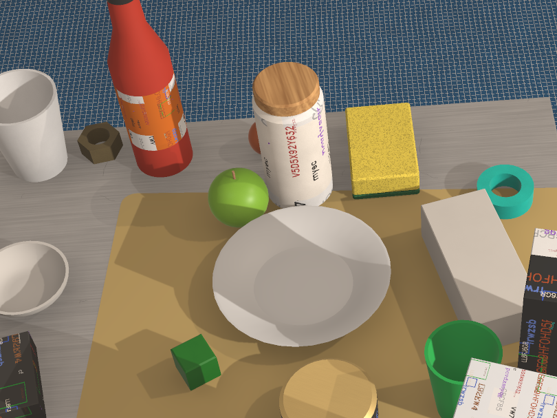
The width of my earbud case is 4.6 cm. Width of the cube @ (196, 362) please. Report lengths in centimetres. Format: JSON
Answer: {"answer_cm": 3.4}
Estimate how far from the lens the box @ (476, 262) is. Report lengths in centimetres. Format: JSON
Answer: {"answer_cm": 109.4}
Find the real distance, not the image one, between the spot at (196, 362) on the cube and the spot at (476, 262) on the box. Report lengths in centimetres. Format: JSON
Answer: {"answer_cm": 27}
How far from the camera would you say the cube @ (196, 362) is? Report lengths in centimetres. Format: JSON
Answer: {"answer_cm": 105.6}
